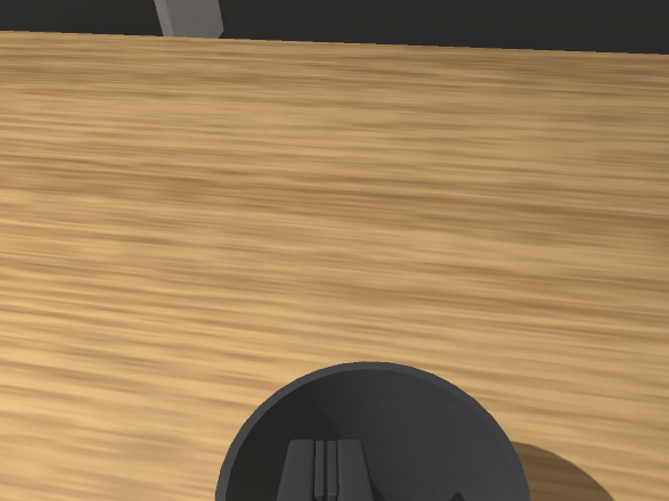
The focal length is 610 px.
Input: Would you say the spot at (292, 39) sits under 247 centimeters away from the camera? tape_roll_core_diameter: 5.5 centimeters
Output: yep
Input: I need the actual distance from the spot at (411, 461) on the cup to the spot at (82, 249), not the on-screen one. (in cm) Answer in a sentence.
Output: The distance is about 24 centimeters.
